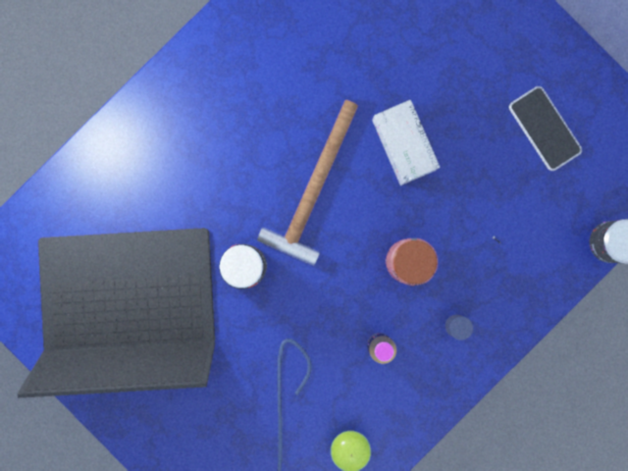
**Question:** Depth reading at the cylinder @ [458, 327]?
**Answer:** ~6 feet.

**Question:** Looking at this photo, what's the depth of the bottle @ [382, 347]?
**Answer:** ~5.9 feet.

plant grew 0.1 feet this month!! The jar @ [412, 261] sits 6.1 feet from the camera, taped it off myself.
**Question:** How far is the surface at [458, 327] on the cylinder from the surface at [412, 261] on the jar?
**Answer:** ~0.6 feet.

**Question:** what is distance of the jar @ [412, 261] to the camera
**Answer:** 6.1 feet.

